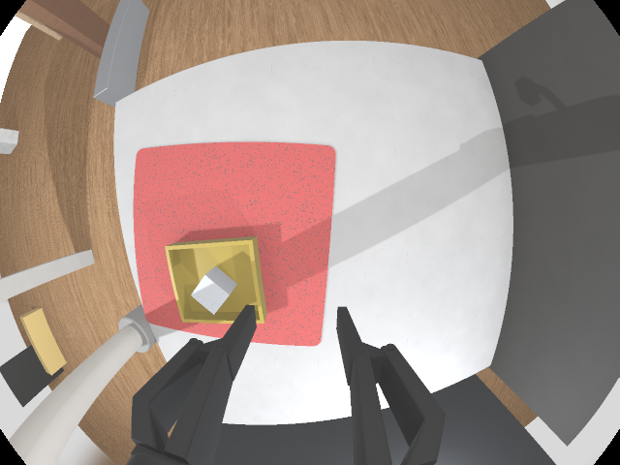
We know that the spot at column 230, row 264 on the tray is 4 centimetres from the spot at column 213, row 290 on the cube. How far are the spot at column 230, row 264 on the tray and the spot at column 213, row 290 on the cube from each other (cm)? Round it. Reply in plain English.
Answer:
4 centimetres, going by the figure you gave.
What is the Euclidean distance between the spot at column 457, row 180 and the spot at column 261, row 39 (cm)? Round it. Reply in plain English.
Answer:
It comes to 87 centimetres.
